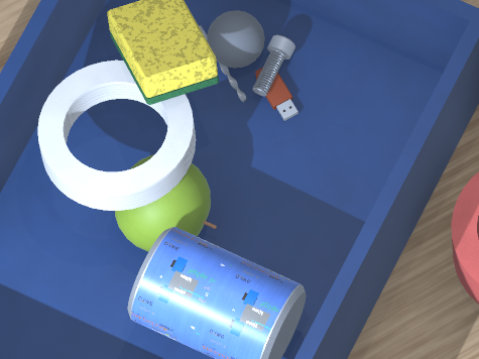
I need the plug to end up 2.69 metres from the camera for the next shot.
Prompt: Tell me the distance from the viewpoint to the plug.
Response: It's 3.54 metres away.

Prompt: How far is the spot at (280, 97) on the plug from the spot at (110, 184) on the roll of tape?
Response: I get 0.18 metres.

